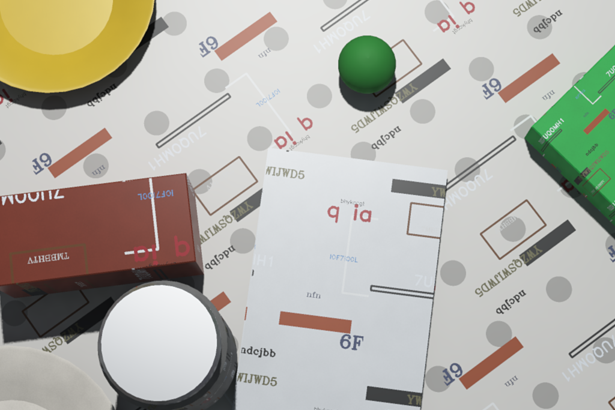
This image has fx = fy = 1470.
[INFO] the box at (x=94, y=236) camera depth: 100.7 cm
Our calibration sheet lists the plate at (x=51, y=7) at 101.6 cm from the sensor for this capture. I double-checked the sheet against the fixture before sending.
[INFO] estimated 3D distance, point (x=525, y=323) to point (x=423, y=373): 7.7 cm
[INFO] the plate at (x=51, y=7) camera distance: 101.6 cm
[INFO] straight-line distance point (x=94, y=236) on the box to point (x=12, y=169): 11 cm
